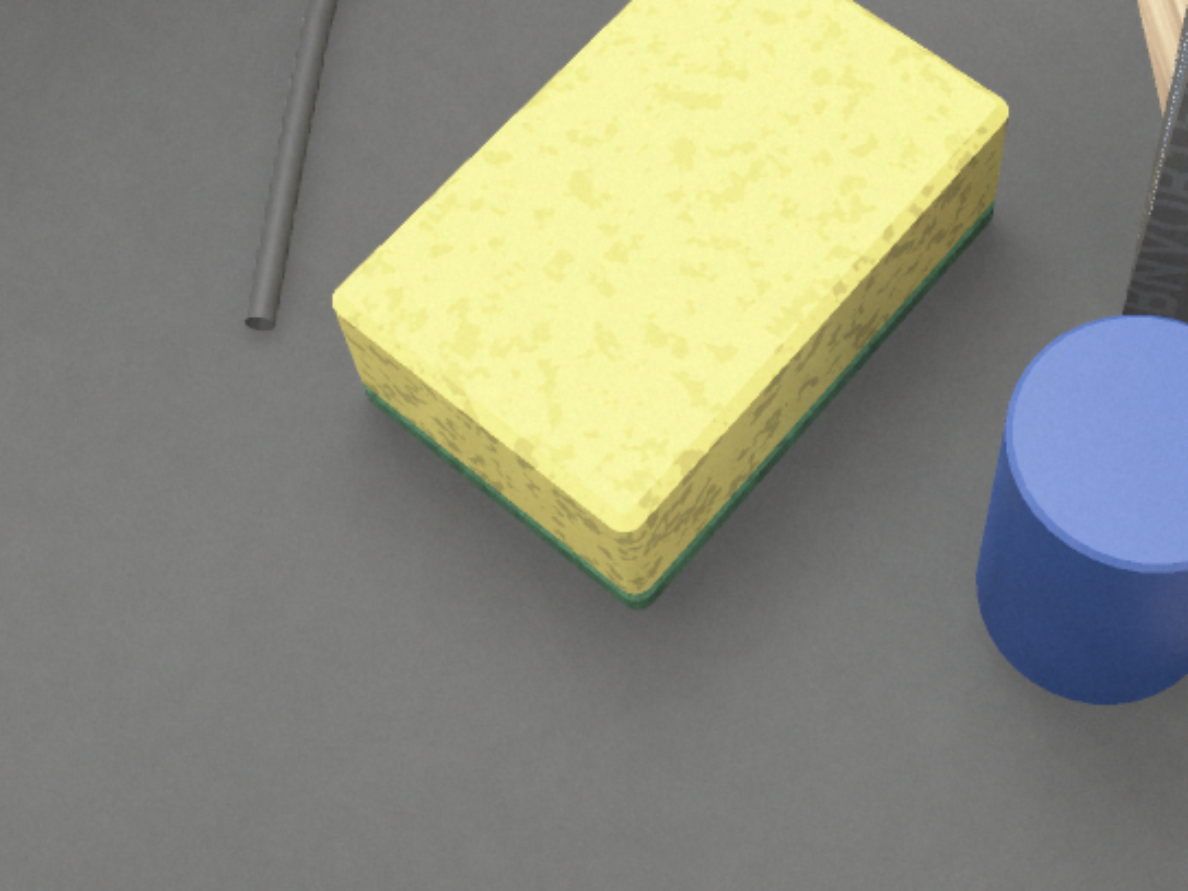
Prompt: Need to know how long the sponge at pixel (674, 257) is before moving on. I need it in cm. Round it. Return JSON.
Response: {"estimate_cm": 10}

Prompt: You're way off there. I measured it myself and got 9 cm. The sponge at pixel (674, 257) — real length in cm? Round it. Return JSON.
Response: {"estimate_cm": 9}

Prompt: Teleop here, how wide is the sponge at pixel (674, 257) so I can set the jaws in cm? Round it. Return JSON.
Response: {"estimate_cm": 6}

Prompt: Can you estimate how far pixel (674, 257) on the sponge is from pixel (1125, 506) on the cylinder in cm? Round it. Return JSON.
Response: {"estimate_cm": 8}

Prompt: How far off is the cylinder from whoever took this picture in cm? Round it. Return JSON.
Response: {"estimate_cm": 27}

